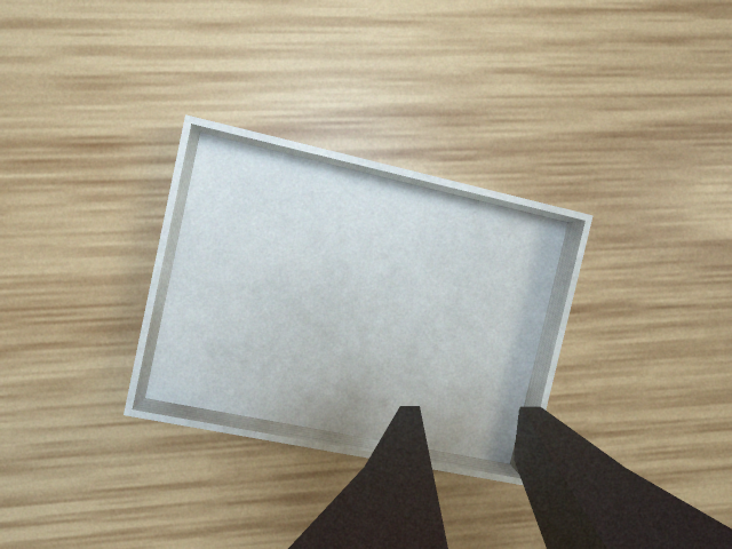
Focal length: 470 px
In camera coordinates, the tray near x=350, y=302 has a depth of 22.4 cm.
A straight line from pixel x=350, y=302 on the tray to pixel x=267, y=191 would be 6.4 cm long.
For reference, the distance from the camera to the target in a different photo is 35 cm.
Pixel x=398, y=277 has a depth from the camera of 22.6 cm.
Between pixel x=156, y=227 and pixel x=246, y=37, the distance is 9.5 cm.
